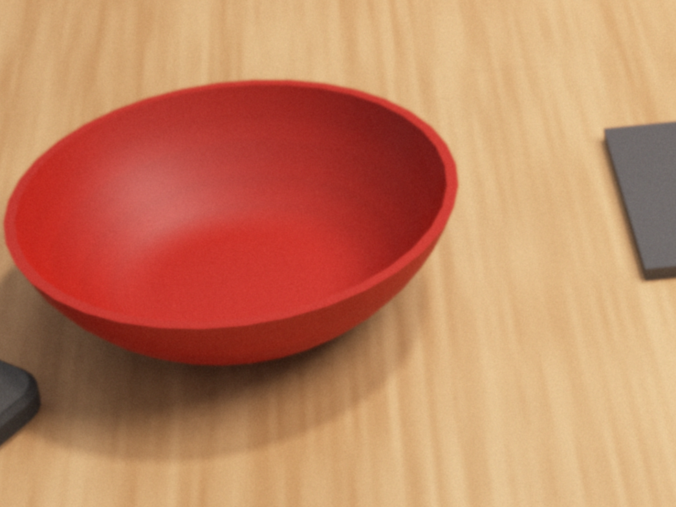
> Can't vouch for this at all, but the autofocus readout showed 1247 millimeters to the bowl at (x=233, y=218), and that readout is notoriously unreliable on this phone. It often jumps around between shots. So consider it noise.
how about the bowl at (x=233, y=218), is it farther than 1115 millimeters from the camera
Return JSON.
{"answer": false}
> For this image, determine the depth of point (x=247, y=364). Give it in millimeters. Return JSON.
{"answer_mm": 540}
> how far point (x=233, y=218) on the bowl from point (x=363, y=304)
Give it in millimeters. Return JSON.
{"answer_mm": 89}
